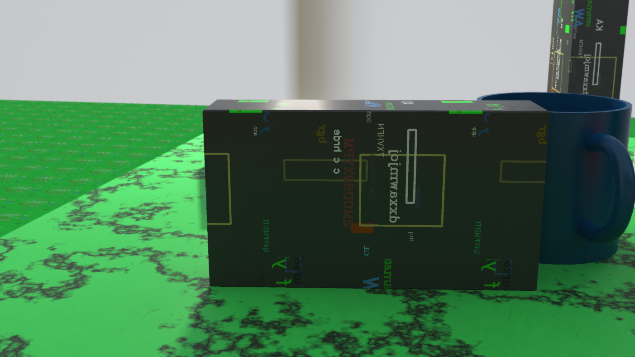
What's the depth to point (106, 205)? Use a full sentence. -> The depth of point (106, 205) is 545 millimeters.
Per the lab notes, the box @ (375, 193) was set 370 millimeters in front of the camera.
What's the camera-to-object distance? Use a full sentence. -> The camera depth at the box @ (375, 193) is 370 millimeters.
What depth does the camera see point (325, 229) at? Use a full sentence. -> Along the camera's viewing axis, point (325, 229) is 376 millimeters out.
